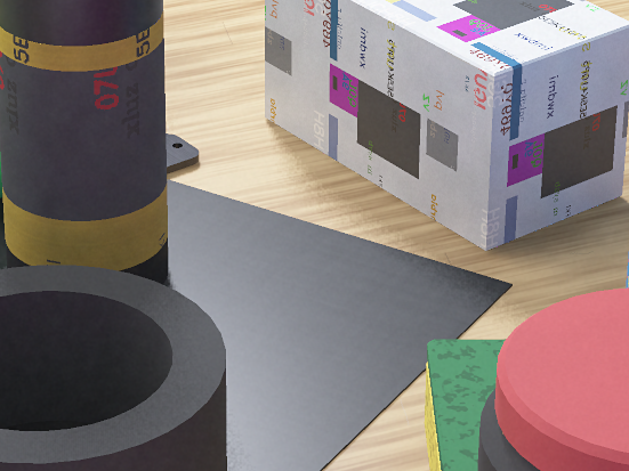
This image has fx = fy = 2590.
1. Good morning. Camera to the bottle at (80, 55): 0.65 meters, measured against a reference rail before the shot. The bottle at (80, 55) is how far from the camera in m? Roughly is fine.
0.65
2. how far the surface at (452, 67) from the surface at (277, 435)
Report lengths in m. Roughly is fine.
0.12
